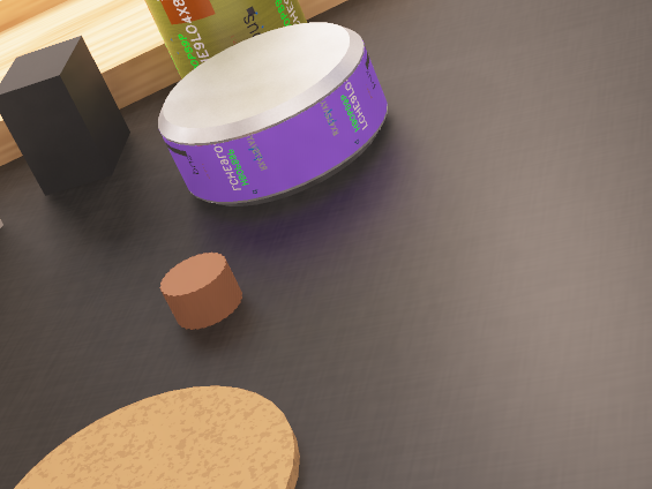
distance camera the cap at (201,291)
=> 468 mm
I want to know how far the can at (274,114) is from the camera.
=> 513 mm
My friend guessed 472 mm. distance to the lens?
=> 513 mm
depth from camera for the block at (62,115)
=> 595 mm
